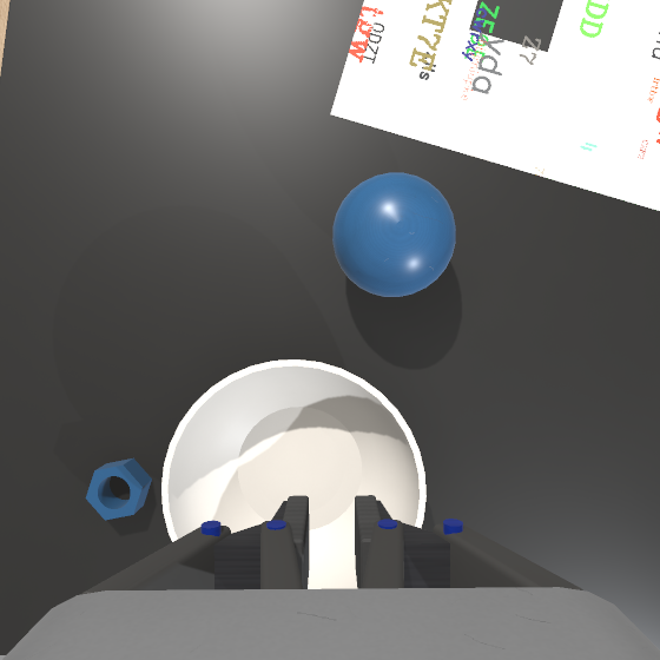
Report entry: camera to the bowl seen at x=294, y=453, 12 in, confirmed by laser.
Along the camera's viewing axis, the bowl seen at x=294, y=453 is 12 in out.
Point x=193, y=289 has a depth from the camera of 12.2 in.
